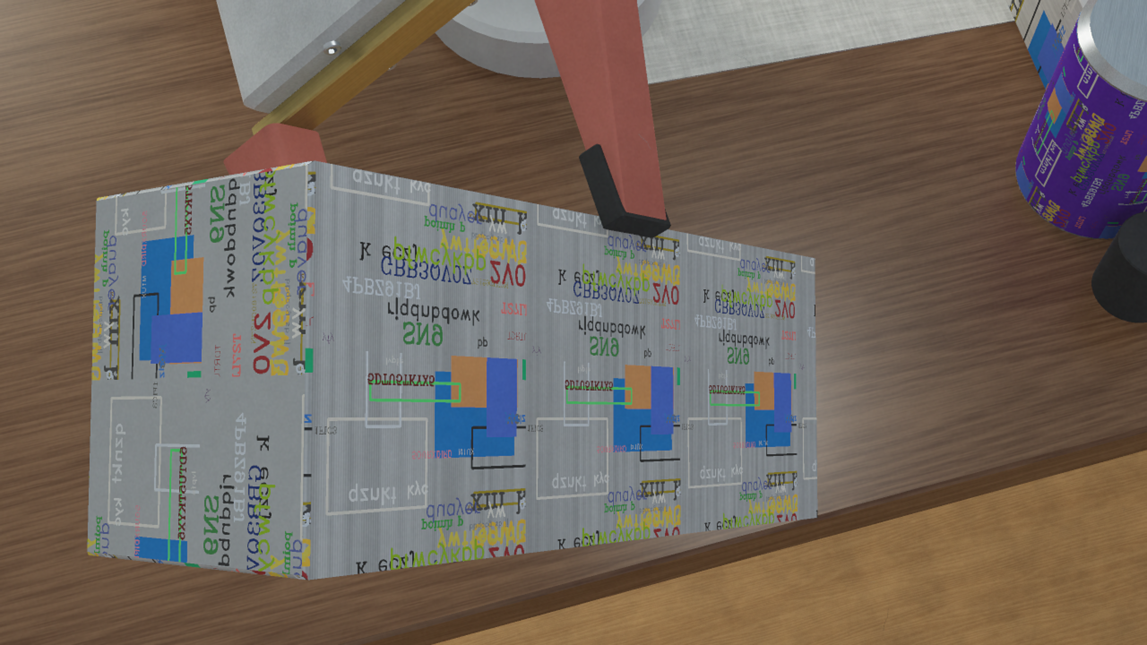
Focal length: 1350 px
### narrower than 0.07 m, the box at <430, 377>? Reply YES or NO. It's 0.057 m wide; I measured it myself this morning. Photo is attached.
YES.

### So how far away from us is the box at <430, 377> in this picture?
Roughly 0.202 m.

